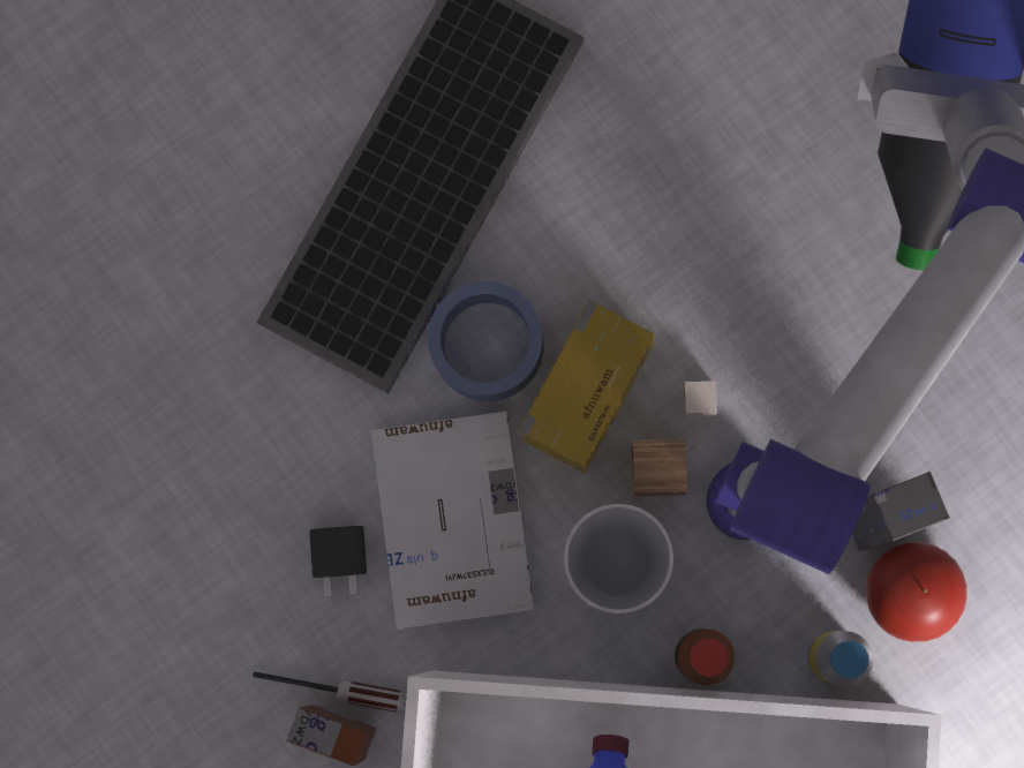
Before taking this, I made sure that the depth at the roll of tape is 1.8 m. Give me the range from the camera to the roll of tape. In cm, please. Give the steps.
Distance ≈ 180.0 cm (from the question)
So the depth is 180.0 cm.
